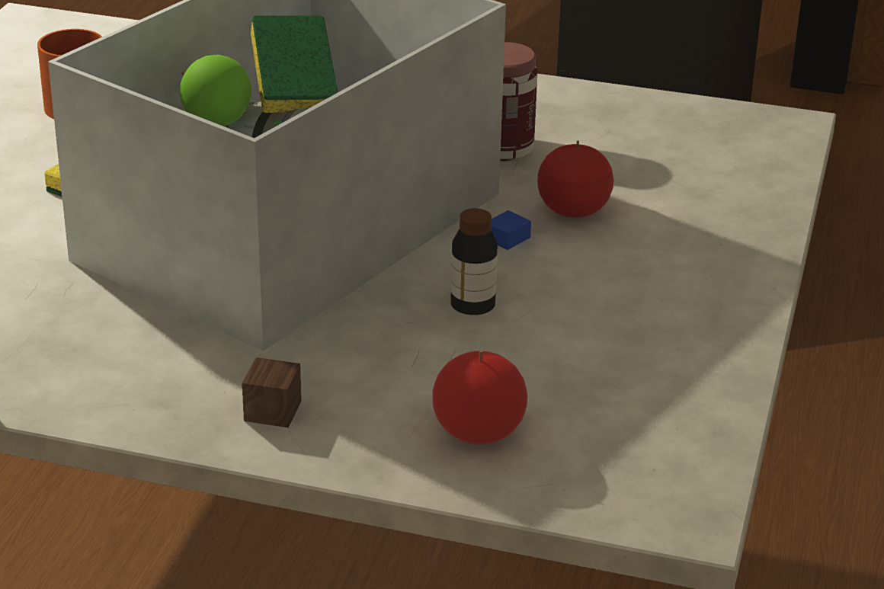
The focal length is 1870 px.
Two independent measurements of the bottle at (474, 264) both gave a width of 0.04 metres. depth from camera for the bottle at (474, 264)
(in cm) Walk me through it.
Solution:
Physical span ≈ 4.0 cm (from the question)
Endpoints: (452, 260), (496, 262)
Span in the image = √((496 − 452)² + (262 − 260)²) = 44 px
Depth = focal length × physical span ÷ span in the image = 1870 × 4.0 ÷ 44 = 170.0 cm
